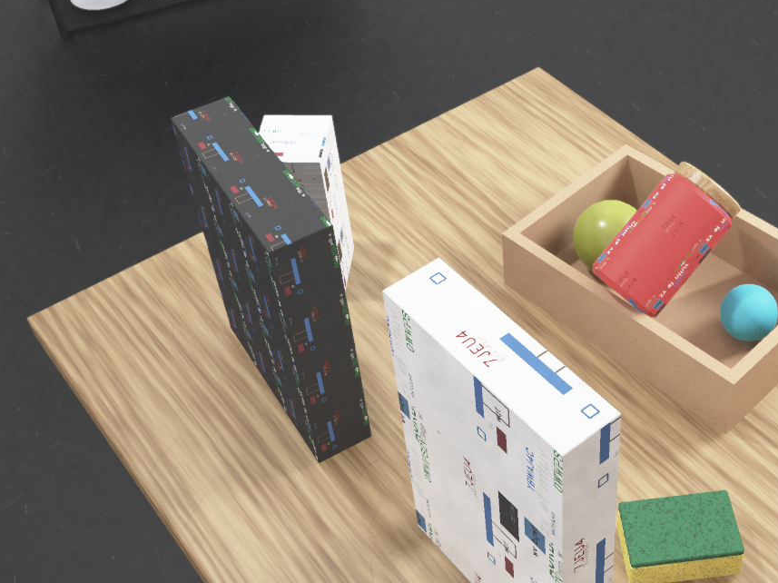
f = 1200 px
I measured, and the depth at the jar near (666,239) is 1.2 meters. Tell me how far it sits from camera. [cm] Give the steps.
Distance from the camera = 120.0 cm (given)
Answer: 120.0 cm
